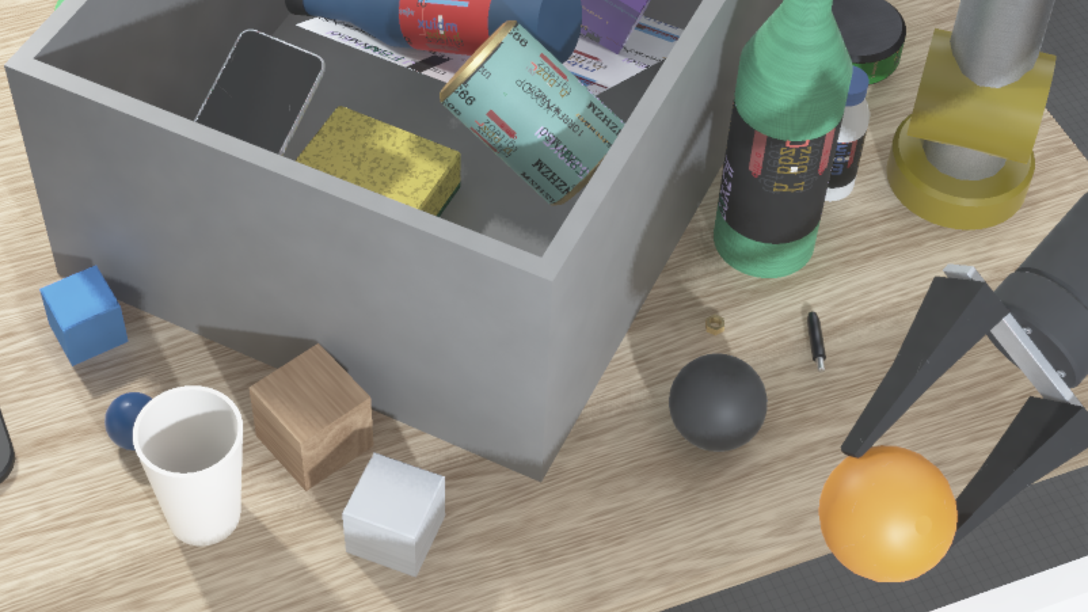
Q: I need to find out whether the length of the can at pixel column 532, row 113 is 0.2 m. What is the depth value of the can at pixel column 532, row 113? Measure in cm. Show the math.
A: Real size ≈ 10.9 cm
Endpoints: (472, 56), (594, 170)
Size in the image = √((594 − 472)² + (170 − 56)²) = 167 px
Focal length ≈ 1910 px
Distance from the camera = focal length × real size ÷ size in the image = 1910 × 10.9 ÷ 167 = 124.7 cm
